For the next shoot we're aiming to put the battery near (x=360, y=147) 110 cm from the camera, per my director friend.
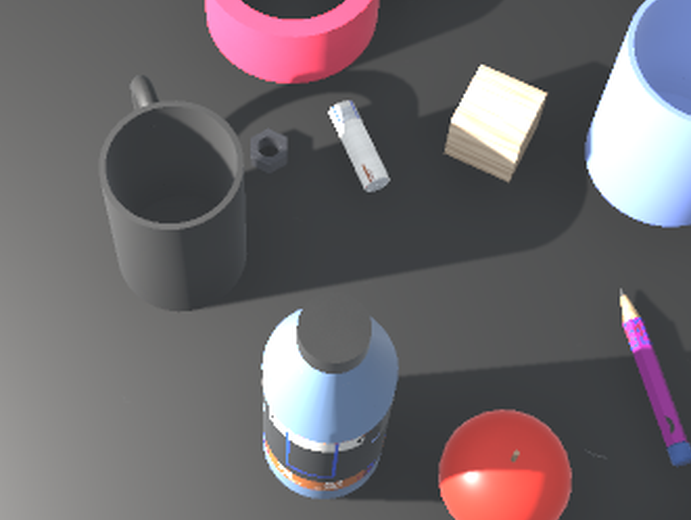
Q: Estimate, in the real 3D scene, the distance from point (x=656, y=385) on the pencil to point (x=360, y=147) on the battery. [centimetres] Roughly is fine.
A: Approximately 19 cm.
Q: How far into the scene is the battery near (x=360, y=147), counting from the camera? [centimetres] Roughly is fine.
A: Approximately 79 cm.
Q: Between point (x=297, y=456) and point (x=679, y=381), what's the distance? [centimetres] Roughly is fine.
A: Approximately 21 cm.
